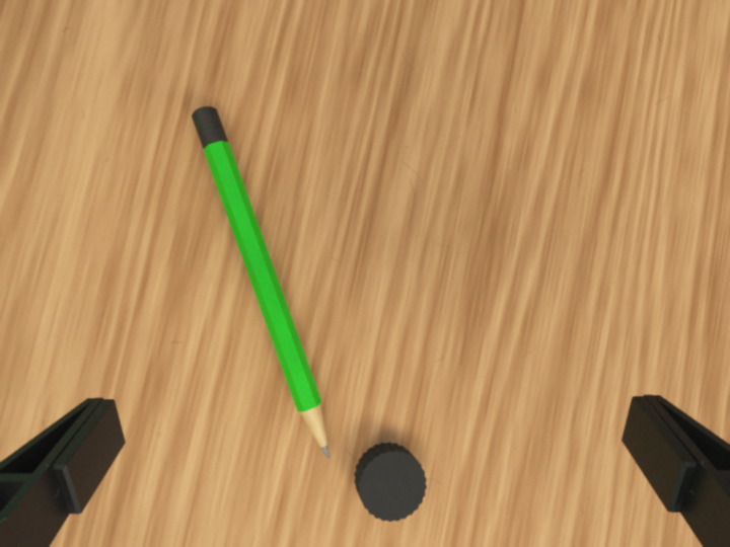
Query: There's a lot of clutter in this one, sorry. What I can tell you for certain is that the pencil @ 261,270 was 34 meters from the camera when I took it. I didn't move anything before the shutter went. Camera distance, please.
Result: 34 meters can't be right. It looks like about 0.2 meters.
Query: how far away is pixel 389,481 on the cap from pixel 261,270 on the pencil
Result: 0.099 meters
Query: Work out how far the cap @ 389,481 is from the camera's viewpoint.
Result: 0.202 meters
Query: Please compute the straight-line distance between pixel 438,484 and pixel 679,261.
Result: 0.157 meters
